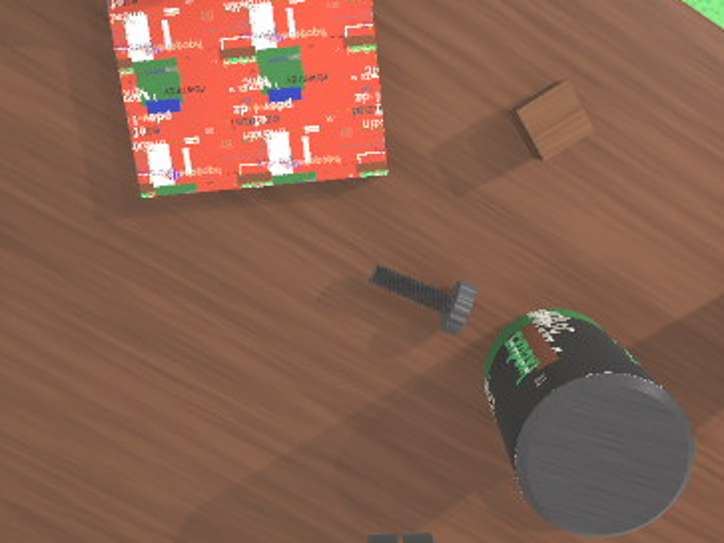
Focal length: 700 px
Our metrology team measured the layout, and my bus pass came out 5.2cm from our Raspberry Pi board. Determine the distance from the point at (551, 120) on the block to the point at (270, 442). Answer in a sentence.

The 3D distance between the point at (551, 120) on the block and the point at (270, 442) comes to 23.2cm.

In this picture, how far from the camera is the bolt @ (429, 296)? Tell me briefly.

In camera coordinates, the bolt @ (429, 296) has a depth of 36cm.

